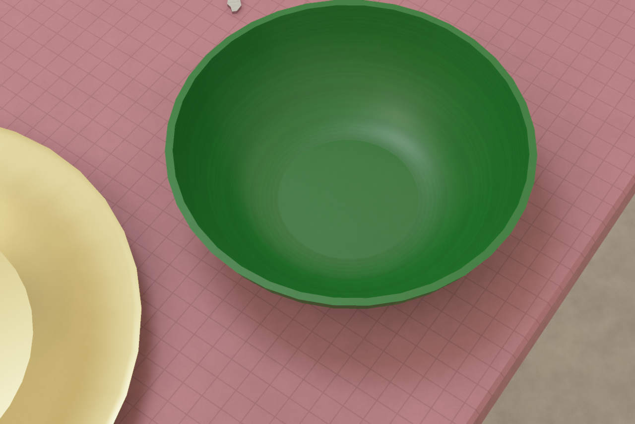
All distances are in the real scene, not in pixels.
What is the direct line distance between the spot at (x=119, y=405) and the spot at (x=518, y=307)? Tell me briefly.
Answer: Straight line: 16.1cm.
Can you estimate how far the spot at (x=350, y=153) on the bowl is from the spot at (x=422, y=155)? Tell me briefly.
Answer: Around 3.1cm, point to point.
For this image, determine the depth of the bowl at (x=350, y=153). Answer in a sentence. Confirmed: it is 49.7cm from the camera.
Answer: The camera is 49.7cm from the bowl at (x=350, y=153).
